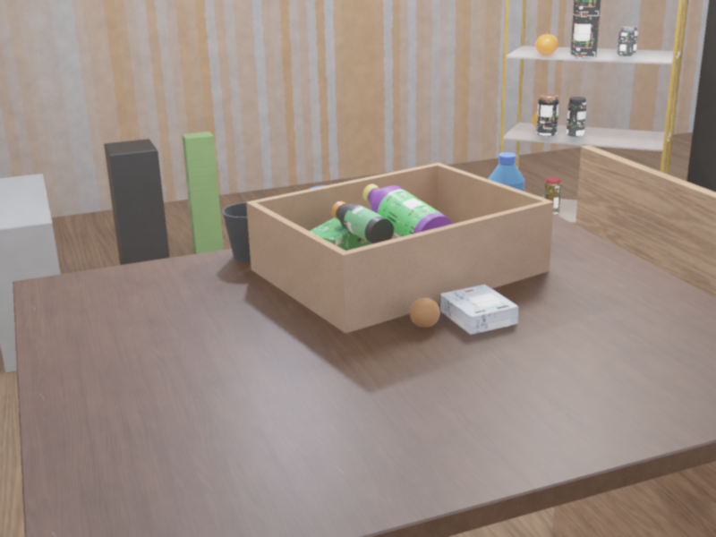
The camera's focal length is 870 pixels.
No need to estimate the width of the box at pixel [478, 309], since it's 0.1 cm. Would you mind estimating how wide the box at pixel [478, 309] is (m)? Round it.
That 0.1 cm doesn't fit this picture. I'd estimate 0.1 meters.
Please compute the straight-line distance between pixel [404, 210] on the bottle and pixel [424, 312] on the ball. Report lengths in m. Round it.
I'd say 0.2 meters.
